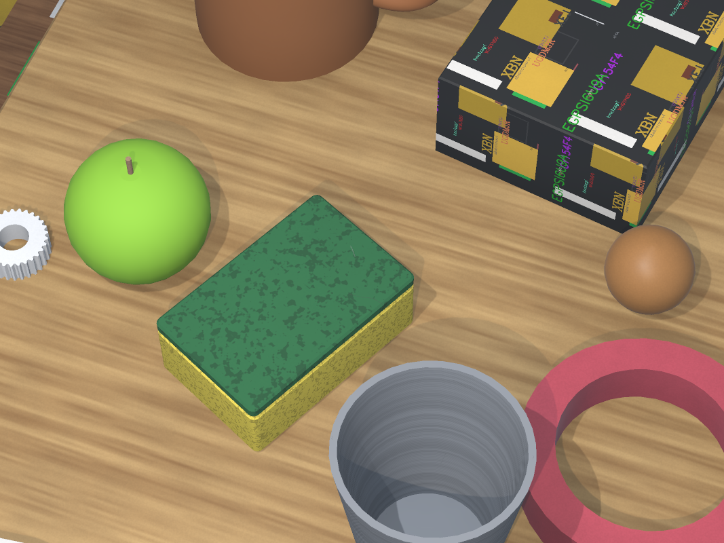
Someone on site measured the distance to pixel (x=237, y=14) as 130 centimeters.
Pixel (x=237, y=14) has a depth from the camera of 130 centimeters.
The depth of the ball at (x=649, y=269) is 120.5 centimeters.
